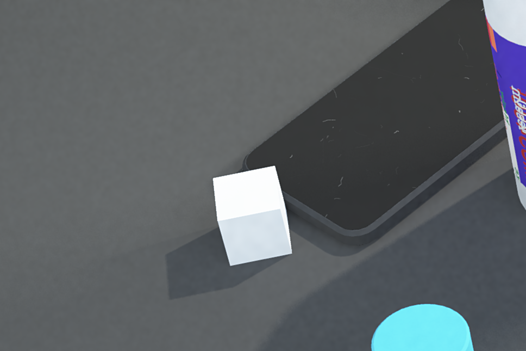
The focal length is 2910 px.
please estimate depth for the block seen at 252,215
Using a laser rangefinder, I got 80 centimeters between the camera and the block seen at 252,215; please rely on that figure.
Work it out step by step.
Distance from the camera = 80.0 cm (your figure)
No estimate is needed, so the answer is 80.0 cm.
